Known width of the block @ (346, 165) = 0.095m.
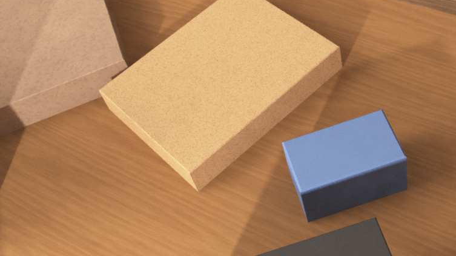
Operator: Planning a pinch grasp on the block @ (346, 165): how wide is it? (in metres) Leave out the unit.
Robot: 0.095
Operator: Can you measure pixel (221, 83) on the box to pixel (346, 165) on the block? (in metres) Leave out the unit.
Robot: 0.171
